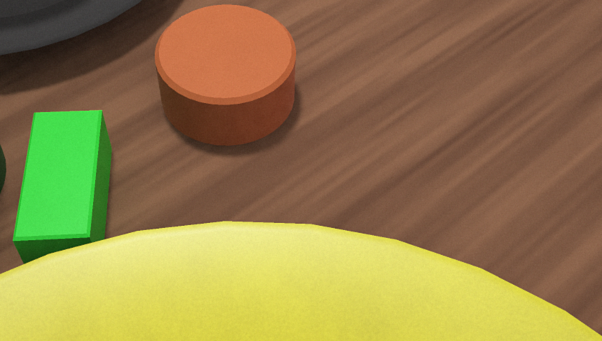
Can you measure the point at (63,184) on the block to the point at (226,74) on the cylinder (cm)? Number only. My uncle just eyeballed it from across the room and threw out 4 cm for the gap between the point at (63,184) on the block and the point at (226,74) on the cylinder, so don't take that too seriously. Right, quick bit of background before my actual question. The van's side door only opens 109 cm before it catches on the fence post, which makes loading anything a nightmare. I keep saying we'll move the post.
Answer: 6
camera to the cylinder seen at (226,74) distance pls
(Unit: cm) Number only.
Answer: 24
